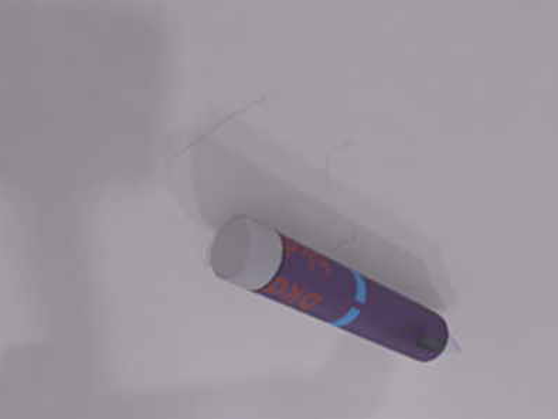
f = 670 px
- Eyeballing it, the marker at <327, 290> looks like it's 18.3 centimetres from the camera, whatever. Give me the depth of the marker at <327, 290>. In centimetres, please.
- Around 16.2 centimetres
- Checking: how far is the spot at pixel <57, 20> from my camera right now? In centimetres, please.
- Around 11.2 centimetres
